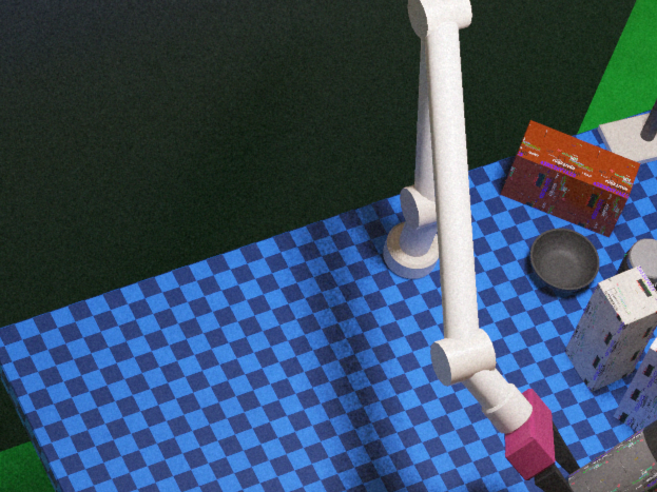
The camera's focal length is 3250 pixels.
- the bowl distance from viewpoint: 4.44 metres.
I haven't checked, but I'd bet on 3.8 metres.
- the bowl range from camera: 4.44 metres.
